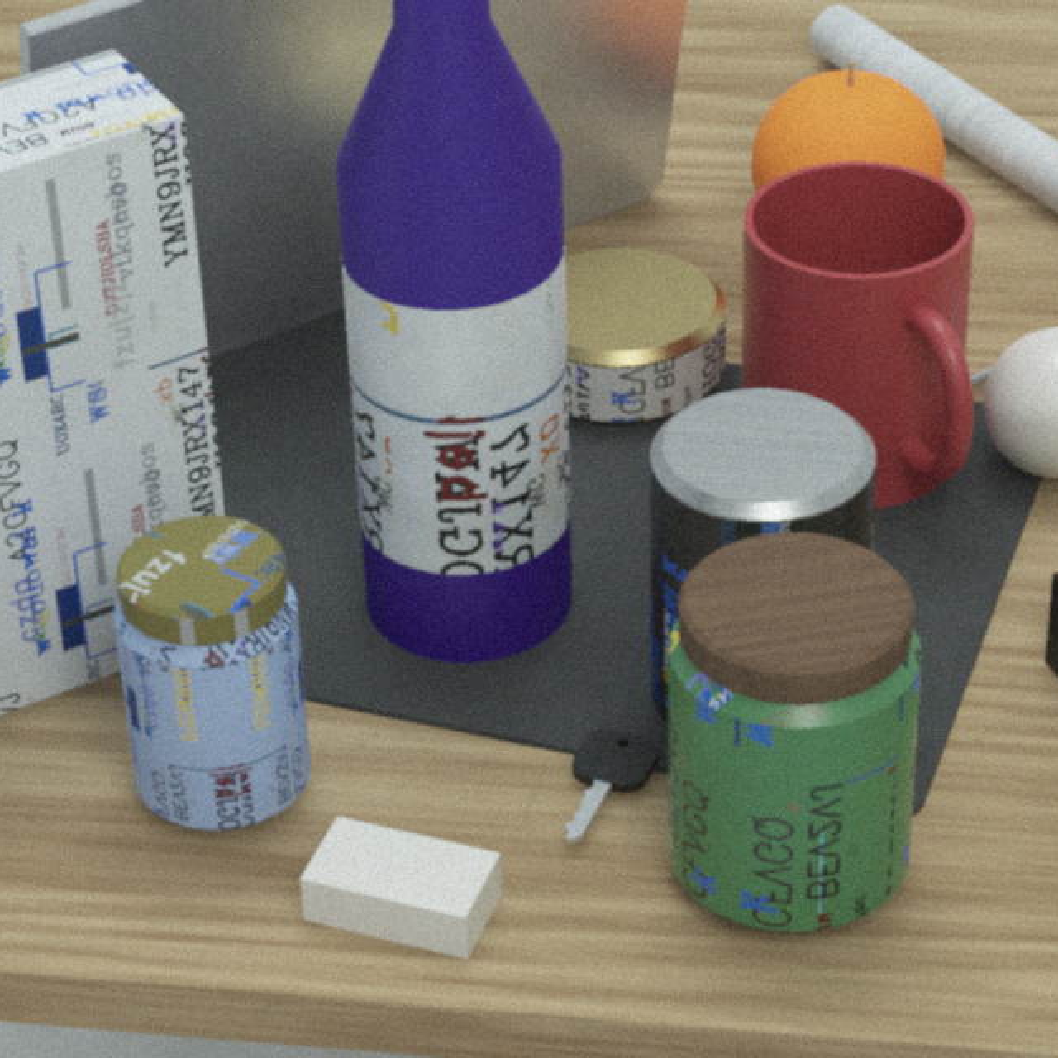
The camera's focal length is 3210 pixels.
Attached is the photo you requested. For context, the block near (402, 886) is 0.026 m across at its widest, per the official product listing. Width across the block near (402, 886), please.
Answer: From what you told me, 0.026 m.
